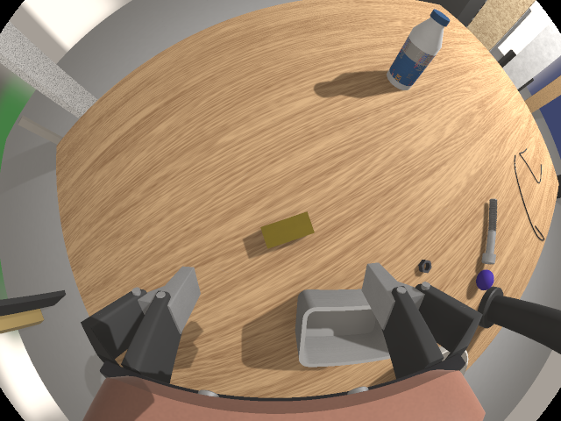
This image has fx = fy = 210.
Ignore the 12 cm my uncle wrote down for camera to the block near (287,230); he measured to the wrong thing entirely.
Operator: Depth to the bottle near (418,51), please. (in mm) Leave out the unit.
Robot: 204
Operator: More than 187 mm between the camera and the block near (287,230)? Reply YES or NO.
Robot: YES
